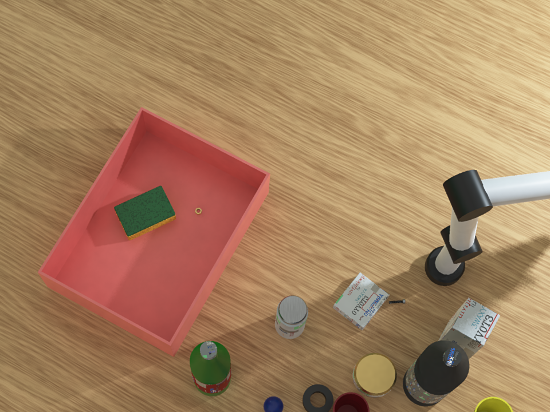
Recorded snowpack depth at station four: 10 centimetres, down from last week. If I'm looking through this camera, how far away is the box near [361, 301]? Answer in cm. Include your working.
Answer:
True span ≈ 7.4 cm
Endpoints: (346, 289), (375, 312)
Span in the image = √((375 − 346)² + (312 − 289)²) = 37 px
Focal length ≈ 1130 px
Distance = focal length × true span / span in the image = 1130 × 7.4 / 37 = 226.0 cm
